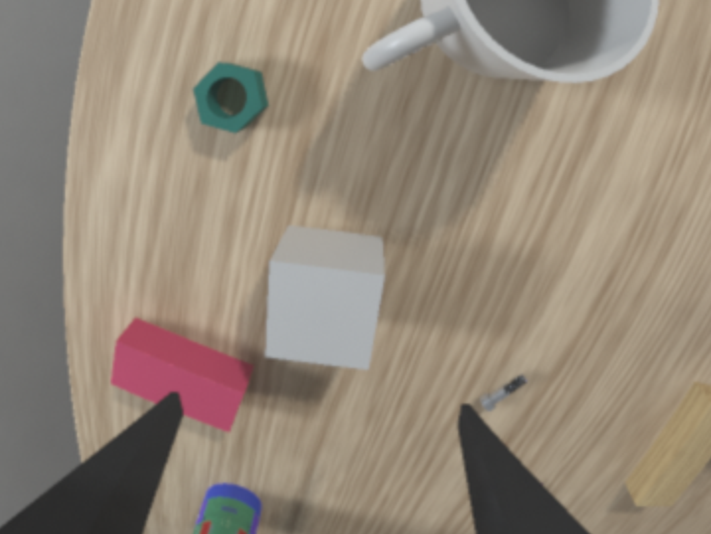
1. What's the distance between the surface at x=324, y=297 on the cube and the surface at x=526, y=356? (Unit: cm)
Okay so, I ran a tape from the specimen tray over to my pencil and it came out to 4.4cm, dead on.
14.9cm.
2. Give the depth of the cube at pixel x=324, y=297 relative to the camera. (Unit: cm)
21.4cm.
